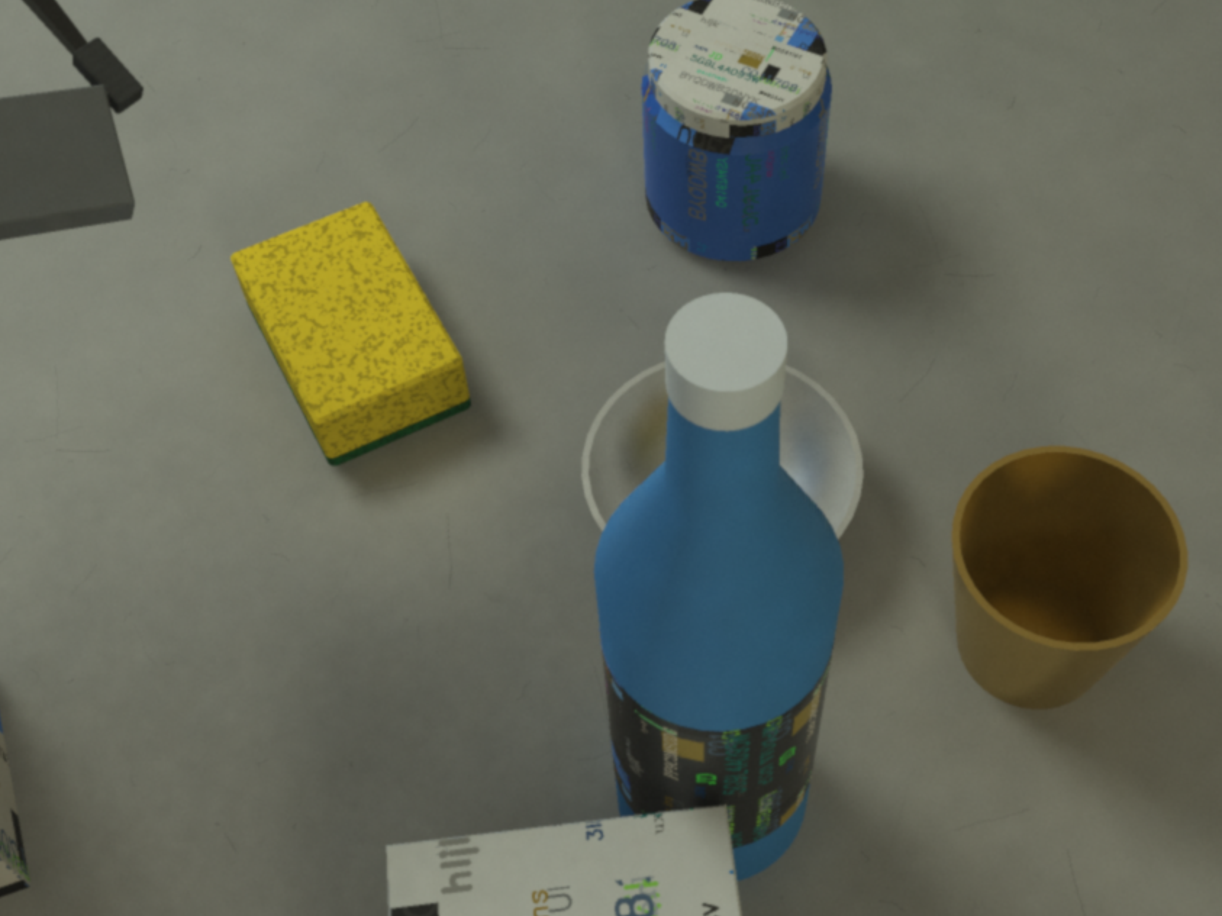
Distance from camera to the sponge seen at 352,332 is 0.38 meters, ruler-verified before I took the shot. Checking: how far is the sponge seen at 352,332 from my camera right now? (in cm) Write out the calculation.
Depth = 38.0 cm (from the question)
Answer: 38.0 cm
